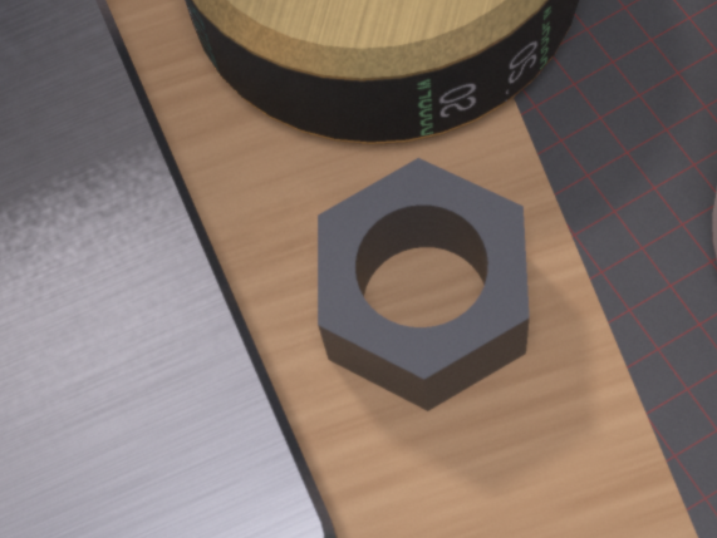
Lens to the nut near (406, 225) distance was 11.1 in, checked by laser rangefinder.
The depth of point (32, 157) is 11.6 in.
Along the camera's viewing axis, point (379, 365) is 10.6 in out.
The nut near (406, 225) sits 11.1 in from the camera.
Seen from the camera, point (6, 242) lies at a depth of 11.3 in.
